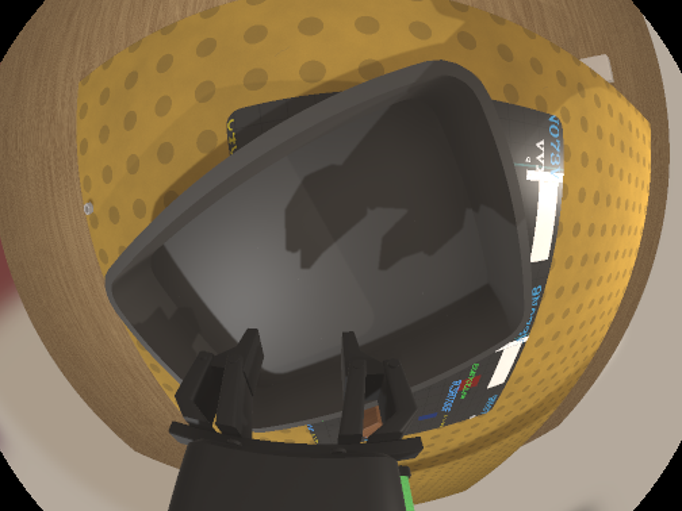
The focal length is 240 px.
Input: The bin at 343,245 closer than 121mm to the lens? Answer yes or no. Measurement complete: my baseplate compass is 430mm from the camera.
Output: No.
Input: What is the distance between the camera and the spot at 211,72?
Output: 107mm.
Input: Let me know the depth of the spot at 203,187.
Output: 88mm.
